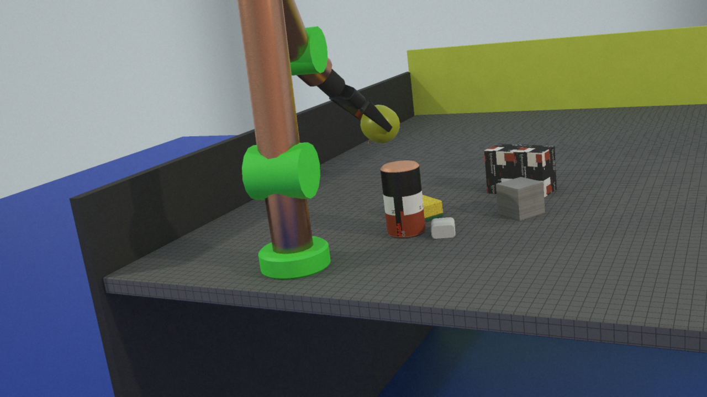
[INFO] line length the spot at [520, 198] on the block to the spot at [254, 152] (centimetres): 46.1
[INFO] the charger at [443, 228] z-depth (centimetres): 123.3
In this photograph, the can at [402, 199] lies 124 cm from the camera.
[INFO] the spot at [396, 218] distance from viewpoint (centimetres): 125.3
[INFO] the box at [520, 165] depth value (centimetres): 140.4
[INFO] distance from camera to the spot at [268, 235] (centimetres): 137.4
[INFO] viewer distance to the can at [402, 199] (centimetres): 124
